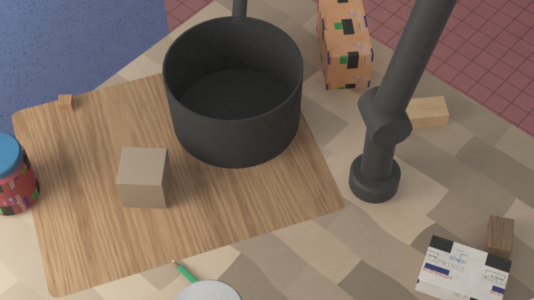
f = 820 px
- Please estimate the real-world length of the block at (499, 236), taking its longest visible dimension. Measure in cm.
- Approximately 5.4 cm
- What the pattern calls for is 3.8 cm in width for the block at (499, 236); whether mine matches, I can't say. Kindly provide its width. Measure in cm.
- Approximately 3.6 cm
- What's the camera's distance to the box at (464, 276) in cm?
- Approximately 105.8 cm
